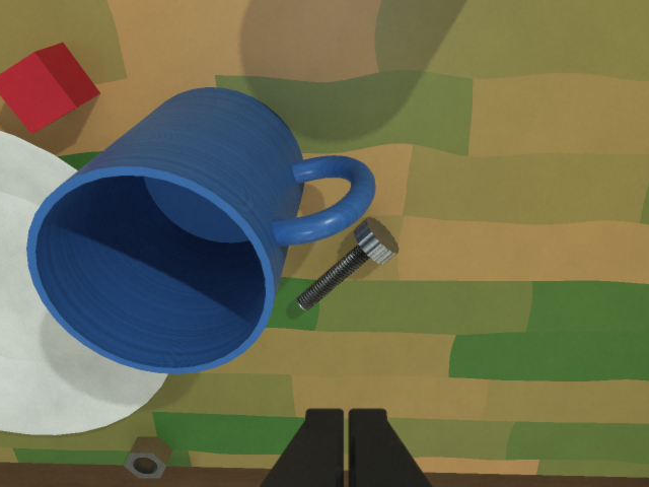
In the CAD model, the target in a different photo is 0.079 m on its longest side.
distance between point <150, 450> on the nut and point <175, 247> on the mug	0.169 m
